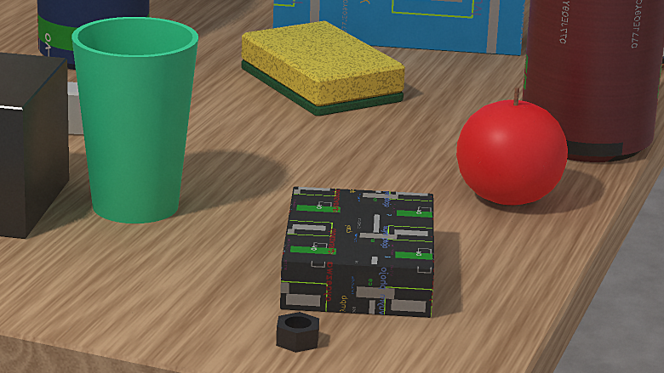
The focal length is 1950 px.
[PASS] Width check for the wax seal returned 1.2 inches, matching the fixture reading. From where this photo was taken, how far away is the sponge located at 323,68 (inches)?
About 47.1 inches.

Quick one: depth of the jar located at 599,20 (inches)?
About 43.2 inches.

